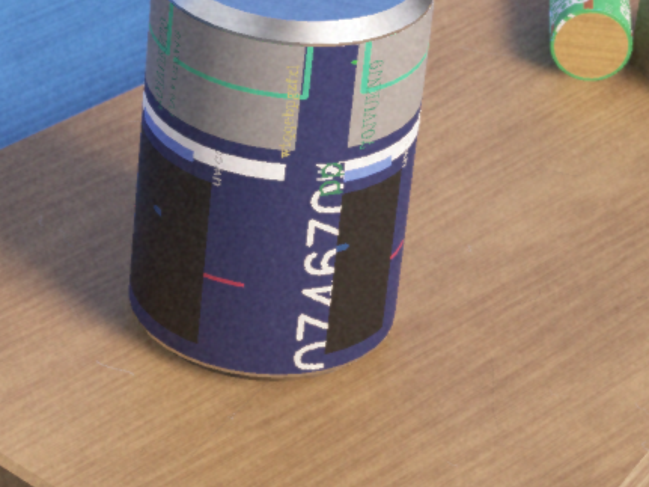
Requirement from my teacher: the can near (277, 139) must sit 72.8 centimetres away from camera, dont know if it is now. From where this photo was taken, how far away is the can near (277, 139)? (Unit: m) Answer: 0.82 meters
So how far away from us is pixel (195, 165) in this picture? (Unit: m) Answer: 0.832 meters
